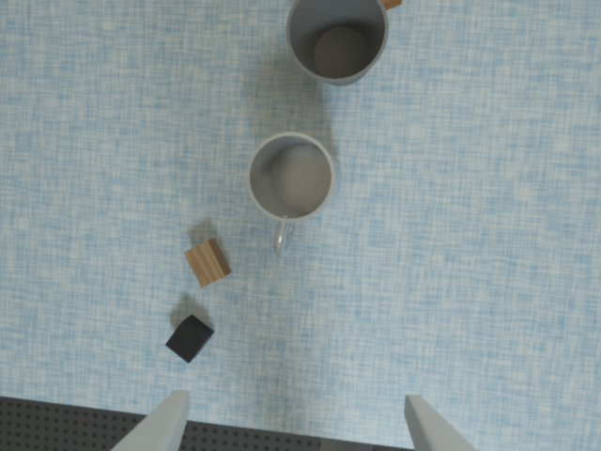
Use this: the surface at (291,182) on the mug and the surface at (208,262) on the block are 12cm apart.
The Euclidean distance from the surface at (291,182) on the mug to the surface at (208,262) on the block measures 12cm.
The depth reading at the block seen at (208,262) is 54cm.
